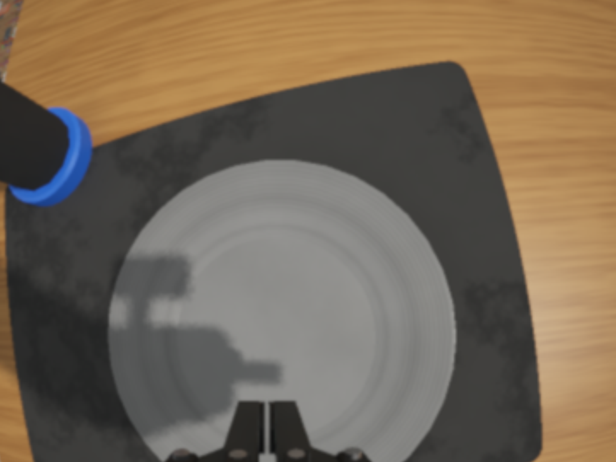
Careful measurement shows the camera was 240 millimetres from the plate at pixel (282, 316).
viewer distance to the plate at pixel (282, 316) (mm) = 240
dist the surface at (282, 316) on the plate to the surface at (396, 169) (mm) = 112
